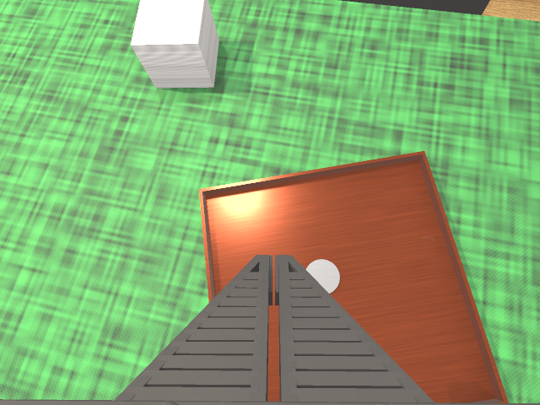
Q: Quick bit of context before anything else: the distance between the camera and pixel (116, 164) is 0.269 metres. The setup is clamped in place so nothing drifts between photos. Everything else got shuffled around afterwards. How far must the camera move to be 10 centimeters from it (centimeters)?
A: 16.9 centimeters.
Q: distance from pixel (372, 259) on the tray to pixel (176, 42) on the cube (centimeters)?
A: 19.5 centimeters.
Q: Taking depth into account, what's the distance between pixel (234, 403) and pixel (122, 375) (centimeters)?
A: 19.5 centimeters.
